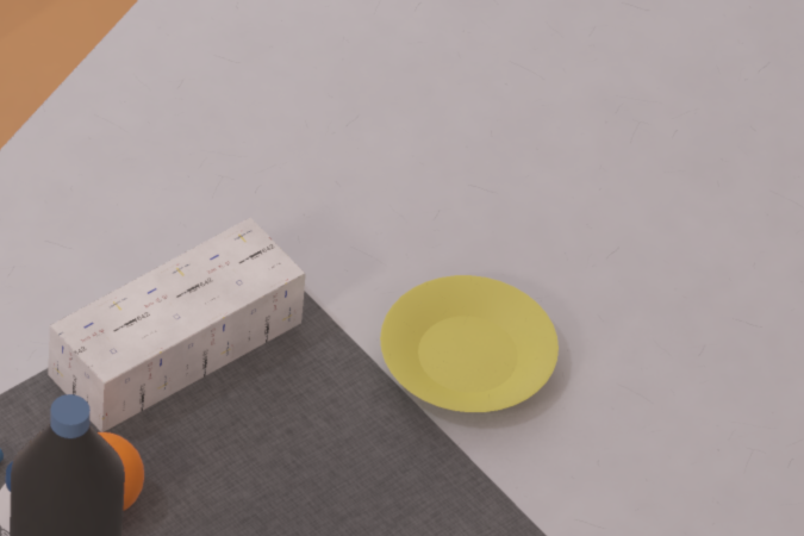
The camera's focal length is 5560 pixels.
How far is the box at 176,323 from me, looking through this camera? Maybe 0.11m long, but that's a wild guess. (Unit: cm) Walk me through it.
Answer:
Actual span ≈ 22.1 cm
Edges: (60, 387), (291, 260)
Apparent span = √((291 - 60)² + (387 - 260)²) = 264 px
Depth = focal length · actual span / apparent span = 5560 · 22.1 / 264 = 465.4 cm
